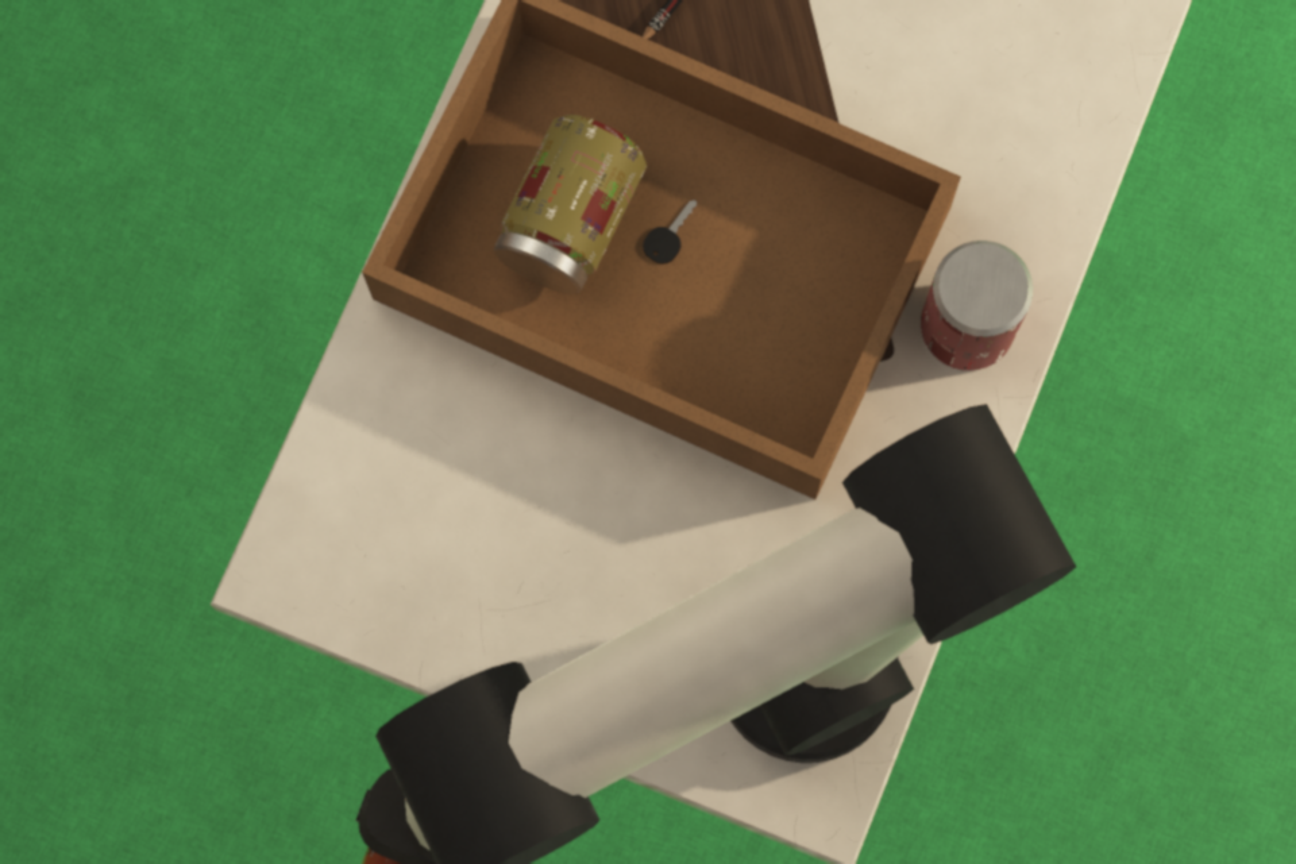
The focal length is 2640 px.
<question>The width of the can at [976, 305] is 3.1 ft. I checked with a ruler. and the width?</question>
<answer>I think there's been a mix-up: it looks like 0.2 ft, not 3.1 ft.</answer>
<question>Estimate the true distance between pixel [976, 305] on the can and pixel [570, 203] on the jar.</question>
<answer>1 ft.</answer>
